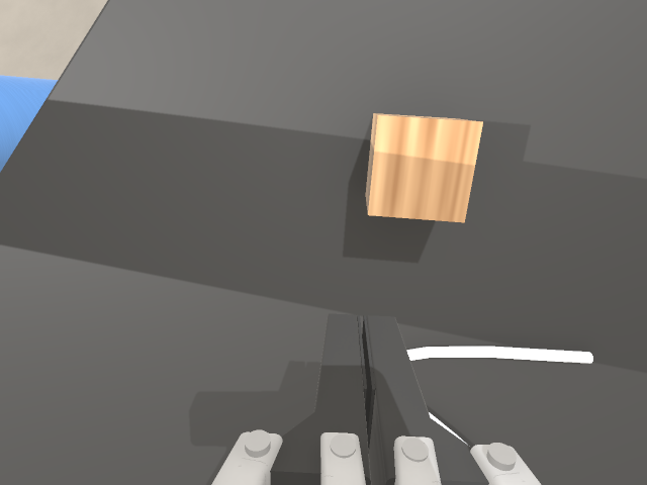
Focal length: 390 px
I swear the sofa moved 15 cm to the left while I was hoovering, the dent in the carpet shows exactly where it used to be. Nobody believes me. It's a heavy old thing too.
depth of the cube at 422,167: 16 cm.
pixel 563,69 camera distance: 18 cm.
